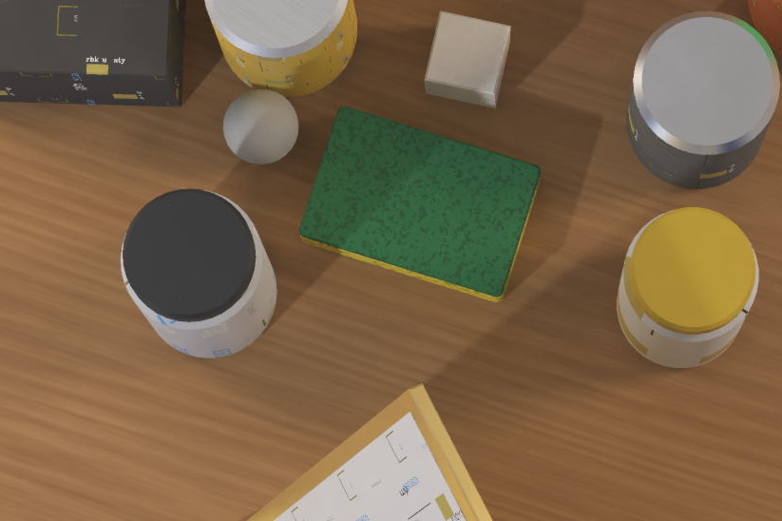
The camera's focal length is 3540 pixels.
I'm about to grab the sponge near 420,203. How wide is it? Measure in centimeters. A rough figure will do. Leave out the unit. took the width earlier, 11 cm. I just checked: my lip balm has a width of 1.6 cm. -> 11
